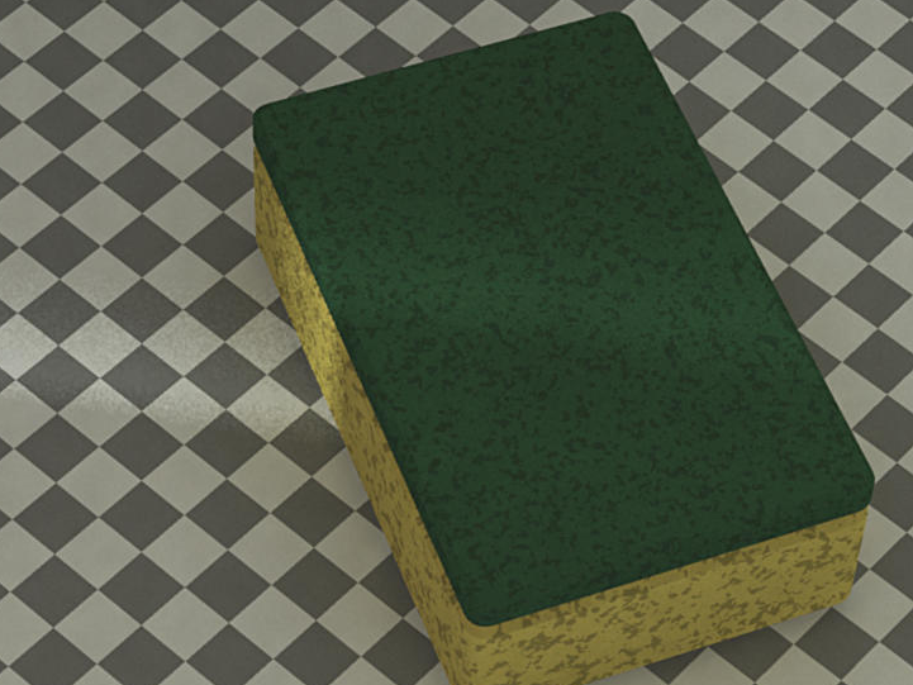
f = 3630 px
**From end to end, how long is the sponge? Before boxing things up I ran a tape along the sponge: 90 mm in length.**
90 mm

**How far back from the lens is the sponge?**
473 mm

